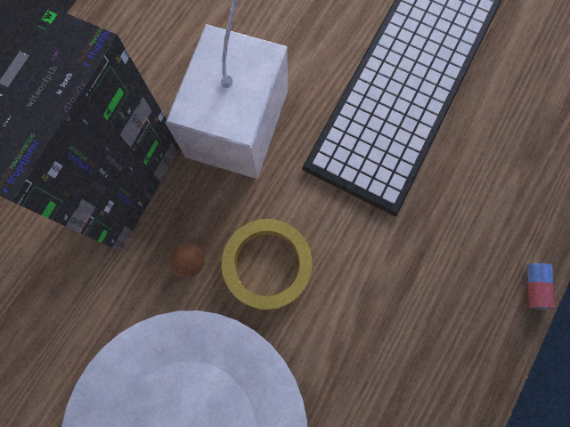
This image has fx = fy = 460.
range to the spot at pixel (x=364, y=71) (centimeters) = 60
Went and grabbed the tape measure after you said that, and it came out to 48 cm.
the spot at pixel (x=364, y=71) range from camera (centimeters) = 48
